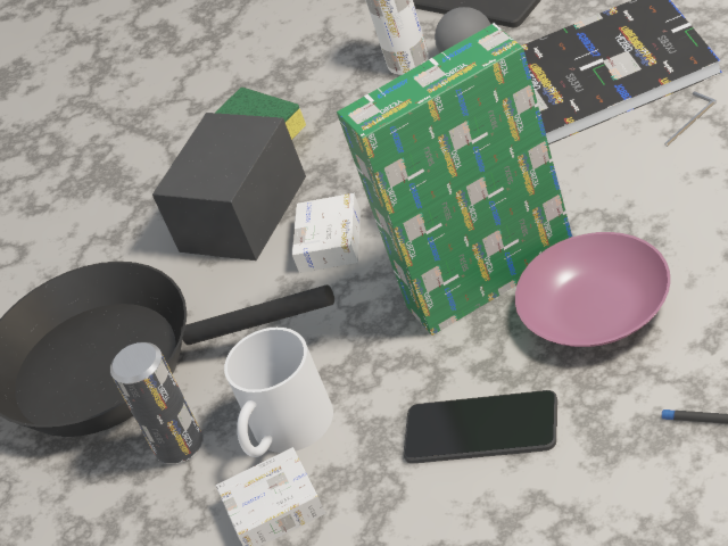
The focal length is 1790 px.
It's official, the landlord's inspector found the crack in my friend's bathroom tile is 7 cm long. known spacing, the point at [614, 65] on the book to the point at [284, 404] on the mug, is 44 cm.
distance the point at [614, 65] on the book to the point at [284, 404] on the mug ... 44 cm
